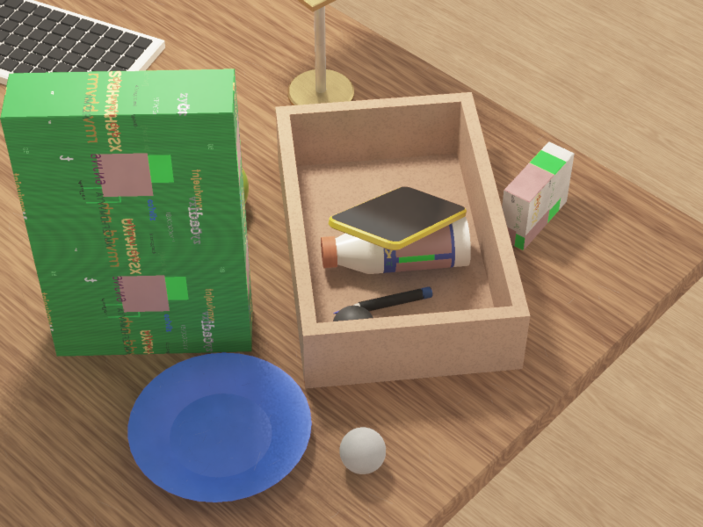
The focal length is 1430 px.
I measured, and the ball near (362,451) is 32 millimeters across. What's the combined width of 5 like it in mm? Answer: 160 millimeters.
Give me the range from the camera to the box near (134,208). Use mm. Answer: Approximately 996 millimeters.
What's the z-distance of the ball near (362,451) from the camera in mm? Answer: Approximately 1019 millimeters.
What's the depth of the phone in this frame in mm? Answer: Approximately 1107 millimeters.
